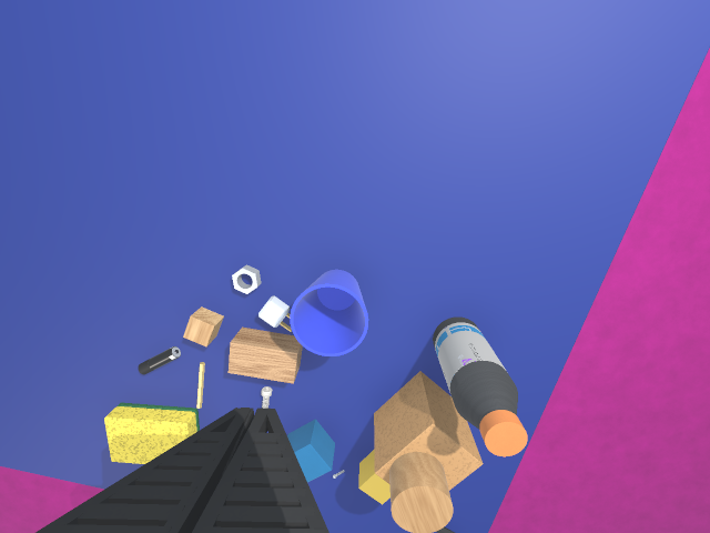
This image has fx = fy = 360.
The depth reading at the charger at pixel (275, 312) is 0.381m.
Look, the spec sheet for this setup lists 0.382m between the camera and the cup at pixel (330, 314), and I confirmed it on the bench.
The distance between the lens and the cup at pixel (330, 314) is 0.382m.
